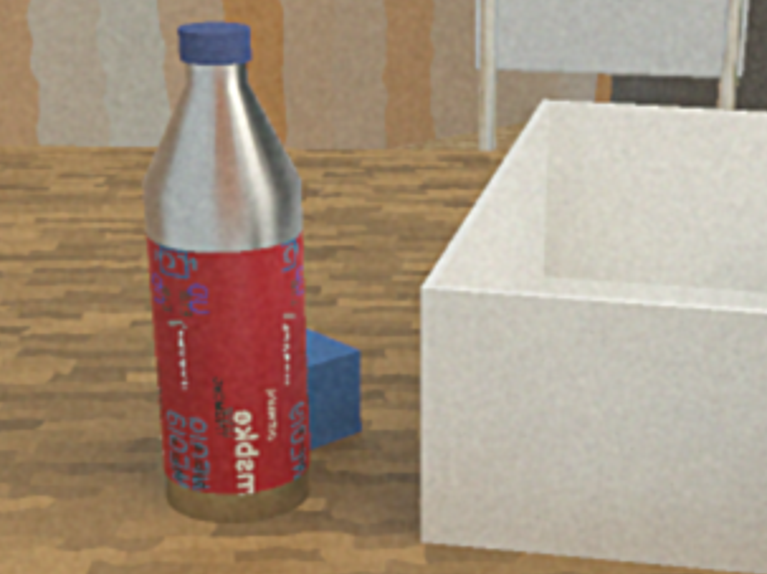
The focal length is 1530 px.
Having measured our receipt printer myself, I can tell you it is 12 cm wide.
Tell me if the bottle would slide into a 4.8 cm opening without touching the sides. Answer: no
